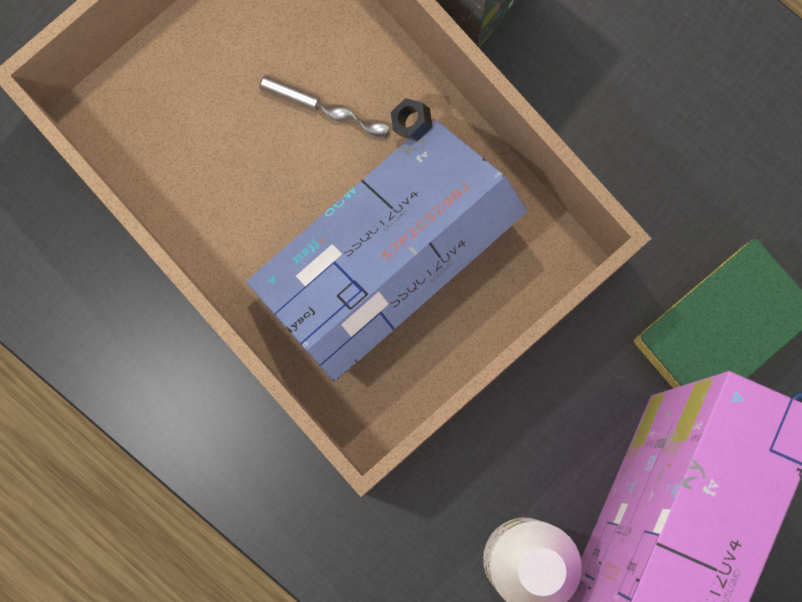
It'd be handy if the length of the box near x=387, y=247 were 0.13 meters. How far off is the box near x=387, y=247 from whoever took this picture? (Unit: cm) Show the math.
Physical size ≈ 18.1 cm
Endpoints: (290, 331), (485, 159)
Size in pixels = √((485 − 290)² + (331 − 159)²) = 260 px
Focal length ≈ 1720 px
Depth = focal length × physical size ÷ size in pixels = 1720 × 18.1 ÷ 260 = 119.7 cm
